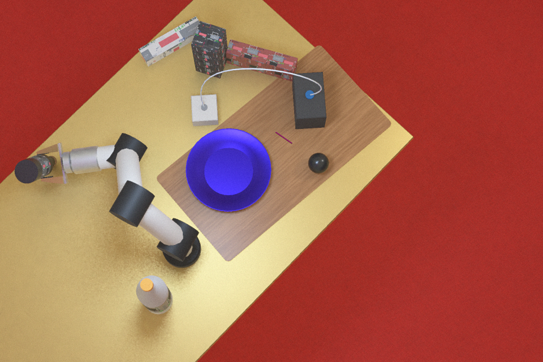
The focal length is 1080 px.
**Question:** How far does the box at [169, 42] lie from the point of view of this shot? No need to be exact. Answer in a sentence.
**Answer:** The depth of the box at [169, 42] is 298 centimetres.

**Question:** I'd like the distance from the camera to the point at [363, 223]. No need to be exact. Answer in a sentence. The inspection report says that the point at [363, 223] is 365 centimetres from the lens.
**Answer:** Seen from the camera, the point at [363, 223] lies at a depth of 365 centimetres.

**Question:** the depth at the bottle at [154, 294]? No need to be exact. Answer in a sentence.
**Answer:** The scene depth at the bottle at [154, 294] is 264 centimetres.

